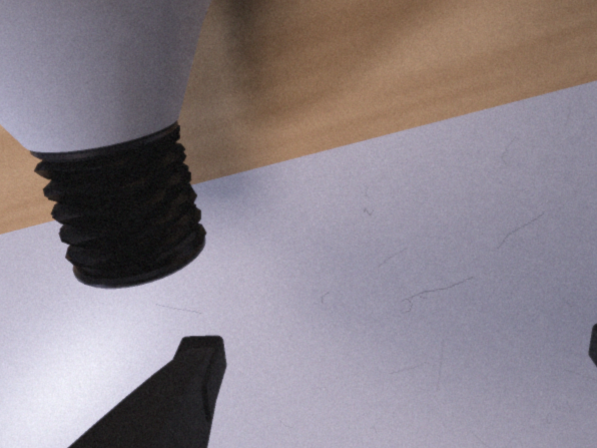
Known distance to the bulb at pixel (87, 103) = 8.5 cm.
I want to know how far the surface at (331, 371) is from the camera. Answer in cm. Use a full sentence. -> The depth of the surface at (331, 371) is 14.7 cm.
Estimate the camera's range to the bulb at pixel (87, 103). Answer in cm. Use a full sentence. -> The camera sees the bulb at pixel (87, 103) at a depth of 8.5 cm.
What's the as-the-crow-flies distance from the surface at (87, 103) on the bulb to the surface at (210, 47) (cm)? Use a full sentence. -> A straight line from the surface at (87, 103) on the bulb to the surface at (210, 47) would be 4 cm long.
